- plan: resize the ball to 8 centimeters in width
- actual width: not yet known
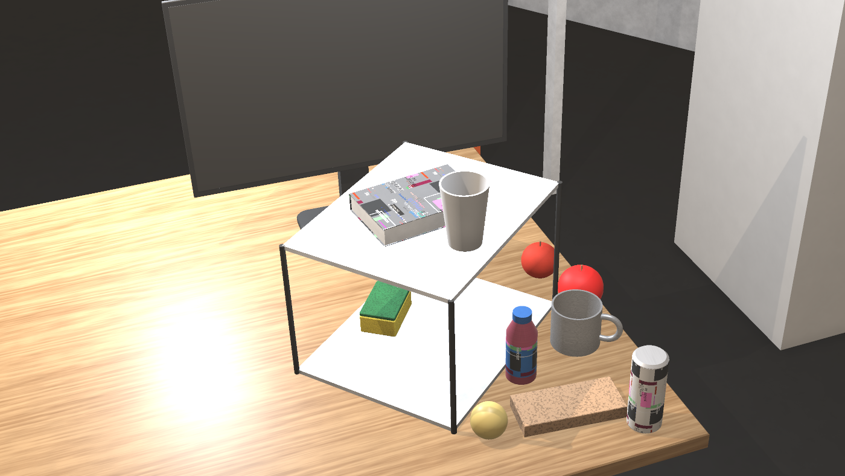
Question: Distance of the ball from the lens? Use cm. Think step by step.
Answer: Physical size ≈ 5.4 cm
Edge pixels: (470, 420), (507, 420)
Size in pixels = 507 − 470 = 37 px
Focal length ≈ 1150 px
Depth = focal length × physical size / size in pixels = 1150 × 5.4 / 37 = 167.8 cm
